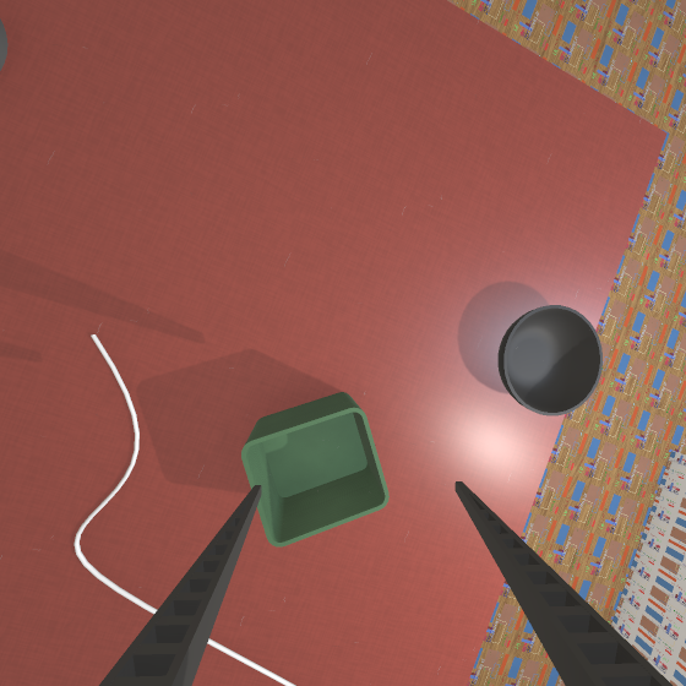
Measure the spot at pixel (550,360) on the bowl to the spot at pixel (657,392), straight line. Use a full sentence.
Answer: The 3D distance between the spot at pixel (550,360) on the bowl and the spot at pixel (657,392) comes to 157.5 cm.
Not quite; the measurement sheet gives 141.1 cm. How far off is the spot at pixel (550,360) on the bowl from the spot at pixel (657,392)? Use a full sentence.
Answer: A string stretched from the spot at pixel (550,360) on the bowl to the spot at pixel (657,392) would measure 141.1 cm.
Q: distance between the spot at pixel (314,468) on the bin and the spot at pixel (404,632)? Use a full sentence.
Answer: The distance from the spot at pixel (314,468) on the bin to the spot at pixel (404,632) is 17.3 cm.
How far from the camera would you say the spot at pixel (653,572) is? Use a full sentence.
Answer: The camera sees the spot at pixel (653,572) at a depth of 111.5 cm.
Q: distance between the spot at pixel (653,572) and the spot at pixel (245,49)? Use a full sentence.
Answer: Between the spot at pixel (653,572) and the spot at pixel (245,49), the distance is 187.6 cm.
